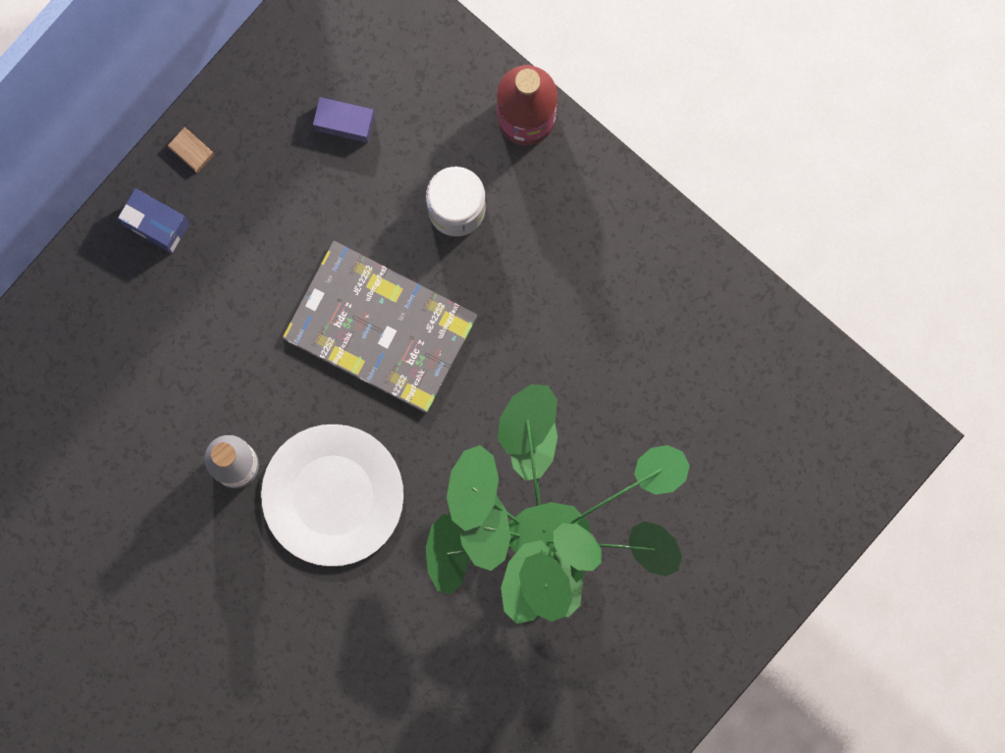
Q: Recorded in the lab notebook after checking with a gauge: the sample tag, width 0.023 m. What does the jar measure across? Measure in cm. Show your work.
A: Distance ≈ 502.6 cm
Opposite edges: (427, 203), (484, 199)
Size in the image = √((484 − 427)² + (203 − 199)²) = 57 px
Focal length ≈ 3980 px
Real size = distance × size in the image / focal length = 502.6 × 57 / 3980 = 7.2 cm
